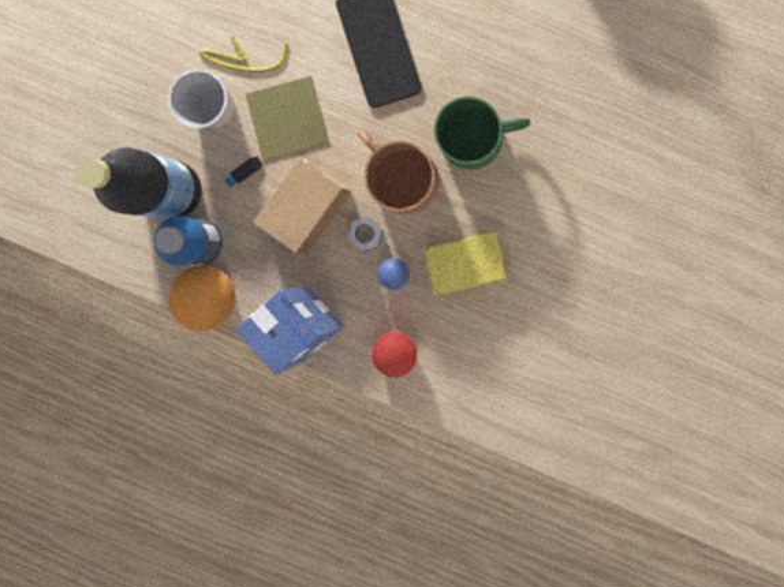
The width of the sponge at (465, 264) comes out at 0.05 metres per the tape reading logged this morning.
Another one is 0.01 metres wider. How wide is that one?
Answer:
0.06 metres
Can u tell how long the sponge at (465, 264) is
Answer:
0.08 metres
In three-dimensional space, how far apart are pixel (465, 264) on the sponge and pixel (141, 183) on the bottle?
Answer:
0.35 metres
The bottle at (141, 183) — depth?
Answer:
1.17 metres
